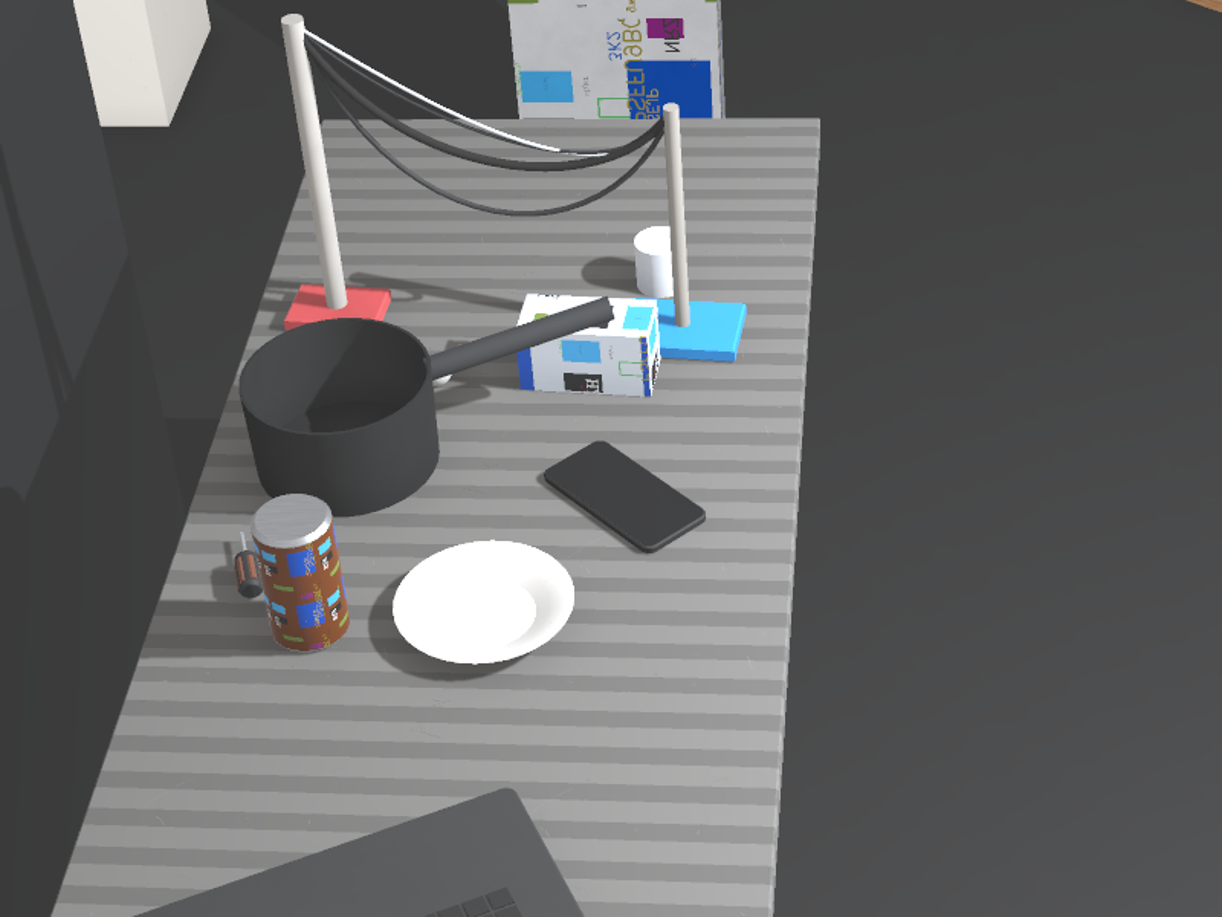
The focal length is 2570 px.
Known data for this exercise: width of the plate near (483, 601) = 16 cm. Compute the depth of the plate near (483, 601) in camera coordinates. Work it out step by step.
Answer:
Actual size = 16.0 cm (from the question)
Opposite edges: (393, 602), (573, 602)
Size in the image = 573 - 393 = 180 px
Depth = focal length × actual size / size in the image = 2570 × 16.0 / 180 = 228.4 cm
